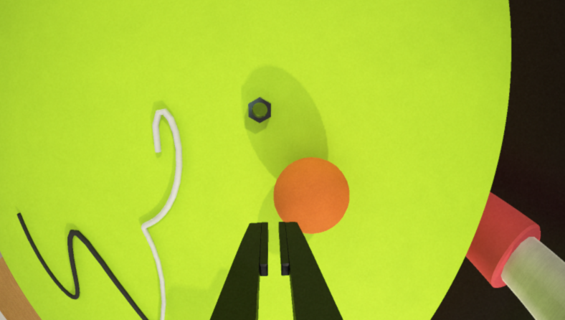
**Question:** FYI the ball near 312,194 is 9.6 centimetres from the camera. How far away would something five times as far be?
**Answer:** 48 centimetres

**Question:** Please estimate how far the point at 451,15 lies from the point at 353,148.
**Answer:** around 10 centimetres

